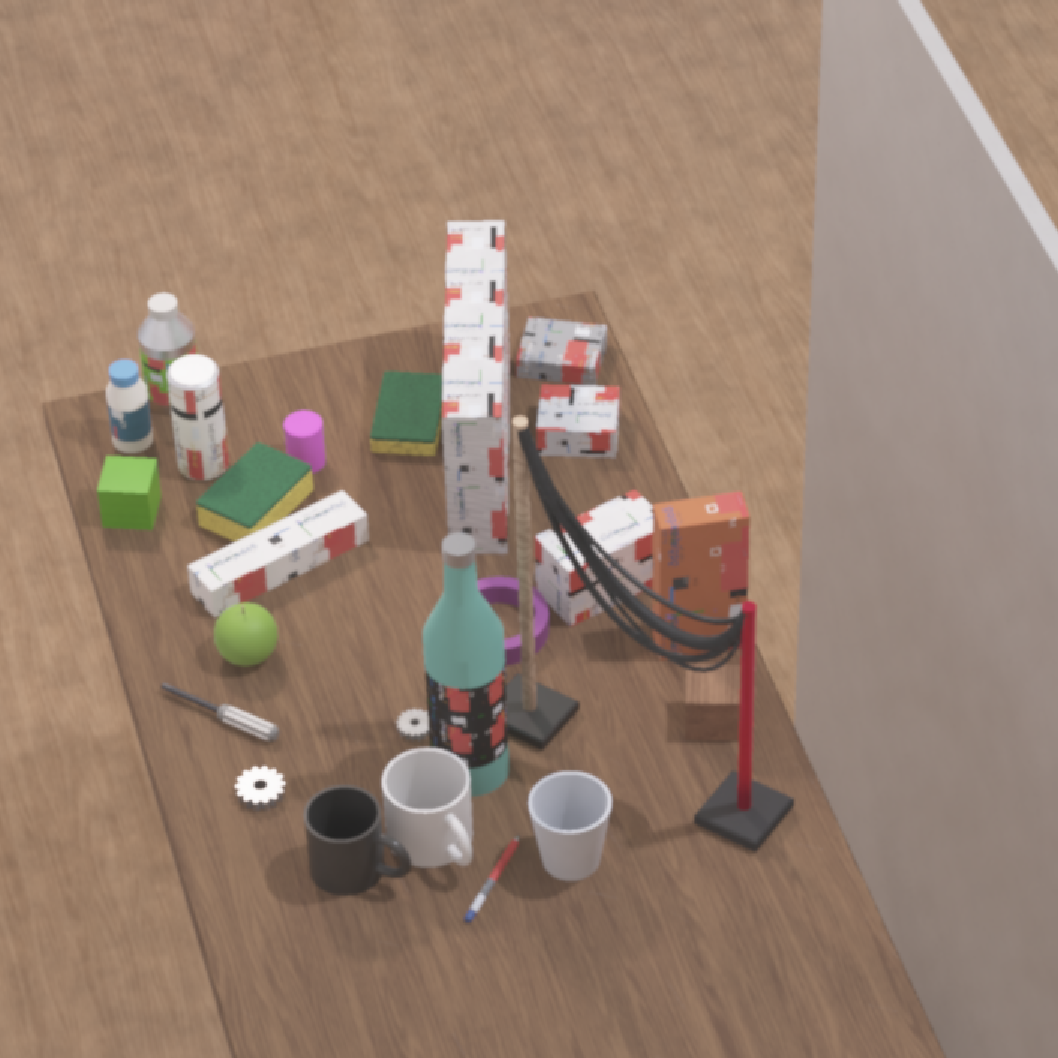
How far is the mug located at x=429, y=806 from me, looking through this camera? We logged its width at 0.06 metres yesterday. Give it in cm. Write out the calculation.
Actual size ≈ 6.0 cm (from the question)
Endpoints: (383, 809), (470, 805)
Size in the image = √((470 − 383)² + (809 − 805)²) = 87 px
Focal length ≈ 3810 px
Distance = focal length × actual size ÷ size in the image = 3810 × 6.0 ÷ 87 = 262.8 cm
